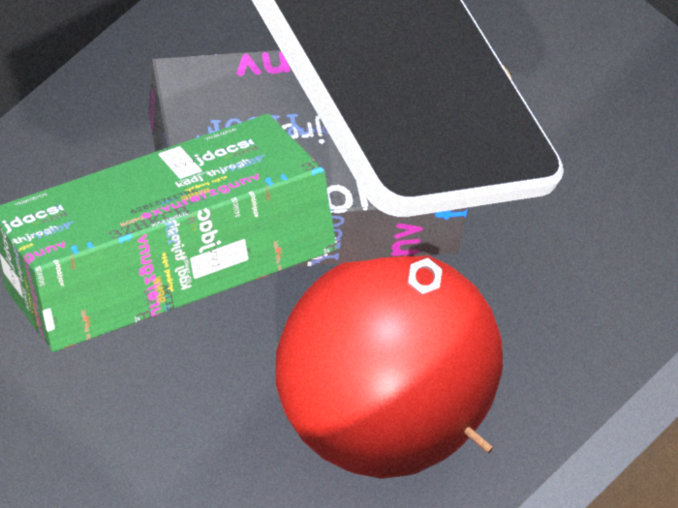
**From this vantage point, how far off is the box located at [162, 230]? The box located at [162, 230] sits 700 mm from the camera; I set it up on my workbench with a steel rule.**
700 mm.

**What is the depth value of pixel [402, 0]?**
~776 mm.

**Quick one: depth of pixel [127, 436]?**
~798 mm.

